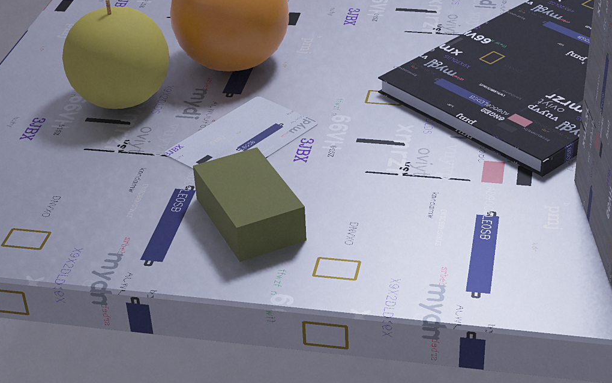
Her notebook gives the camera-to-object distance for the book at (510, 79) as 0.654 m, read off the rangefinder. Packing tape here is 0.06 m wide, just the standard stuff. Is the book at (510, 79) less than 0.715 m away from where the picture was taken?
yes

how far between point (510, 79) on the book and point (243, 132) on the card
0.15 m

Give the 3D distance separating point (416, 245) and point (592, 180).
I get 0.087 m.

